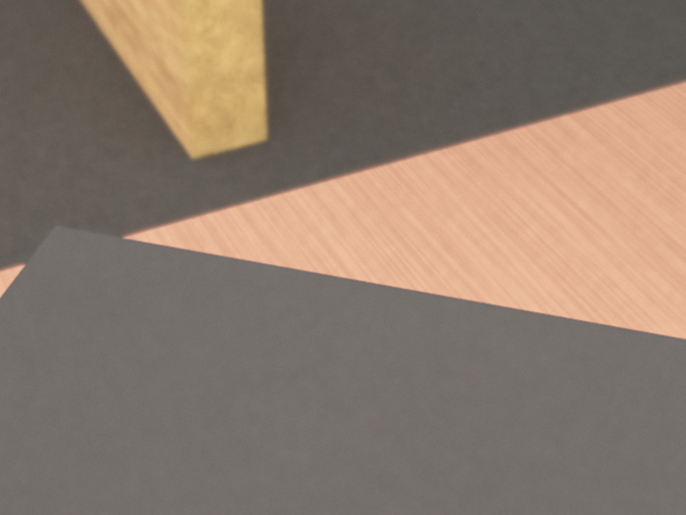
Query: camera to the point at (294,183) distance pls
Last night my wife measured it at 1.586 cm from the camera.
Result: About 1.586 metres, going by the photo. Is 1.586 cm a typo?
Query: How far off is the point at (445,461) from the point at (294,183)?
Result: 1.407 metres
